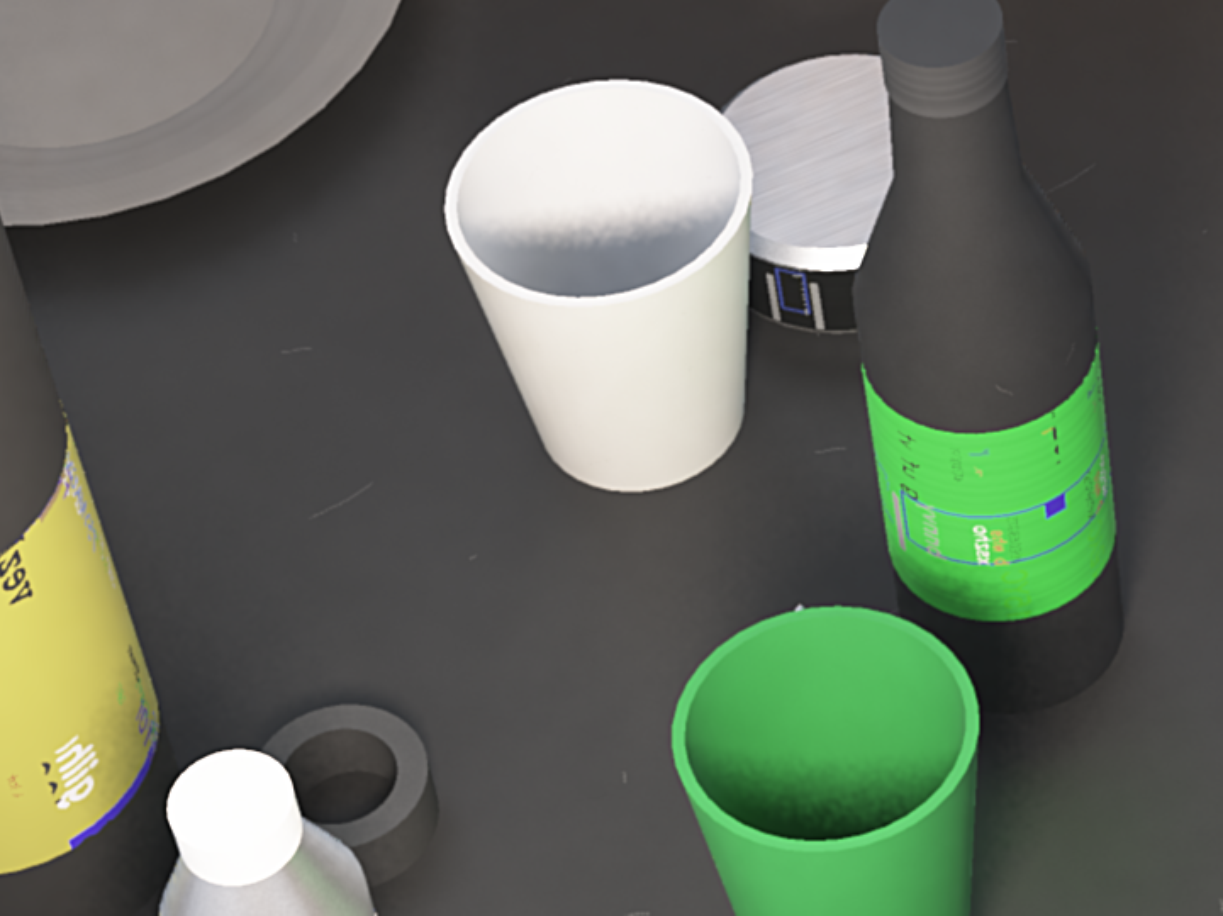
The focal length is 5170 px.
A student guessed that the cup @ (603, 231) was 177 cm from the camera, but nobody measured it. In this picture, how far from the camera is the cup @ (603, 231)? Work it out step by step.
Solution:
Physical span ≈ 7.6 cm
Edges: (498, 338), (749, 226)
Span in the image = √((749 − 498)² + (338 − 226)²) = 275 px
Depth = focal length × physical span / span in the image = 5170 × 7.6 / 275 = 142.9 cm
